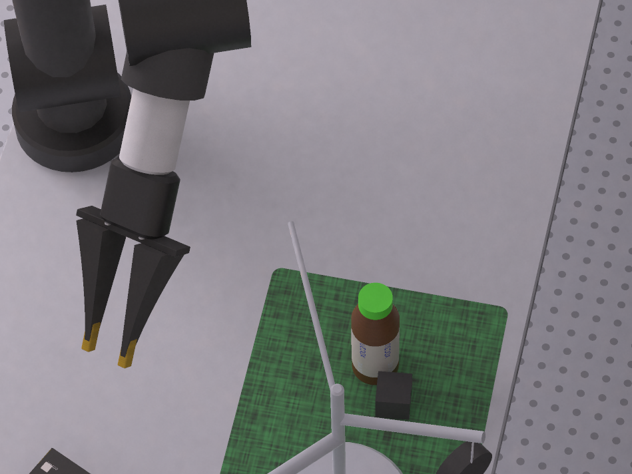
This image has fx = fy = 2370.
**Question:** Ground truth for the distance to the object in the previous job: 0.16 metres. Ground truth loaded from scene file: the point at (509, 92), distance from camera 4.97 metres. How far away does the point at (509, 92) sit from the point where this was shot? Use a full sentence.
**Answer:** Measured from the camera, the point at (509, 92) is 4.97 metres away.

